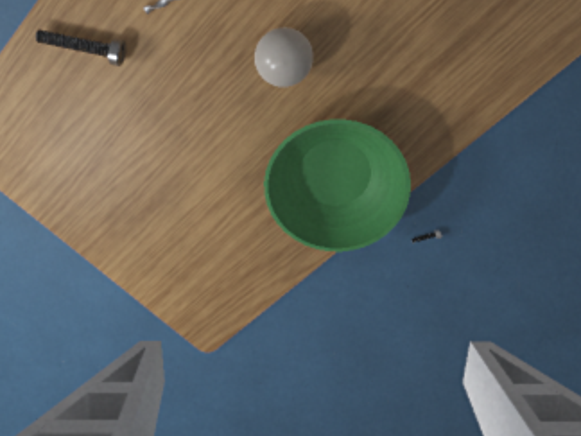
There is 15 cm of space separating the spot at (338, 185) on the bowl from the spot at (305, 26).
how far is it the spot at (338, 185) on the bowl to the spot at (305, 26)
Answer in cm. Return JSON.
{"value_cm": 15}

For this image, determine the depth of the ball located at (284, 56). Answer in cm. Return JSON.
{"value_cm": 40.4}

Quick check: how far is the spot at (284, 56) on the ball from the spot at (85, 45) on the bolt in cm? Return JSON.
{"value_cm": 17.9}

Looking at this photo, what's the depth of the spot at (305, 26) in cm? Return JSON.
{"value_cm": 43.8}

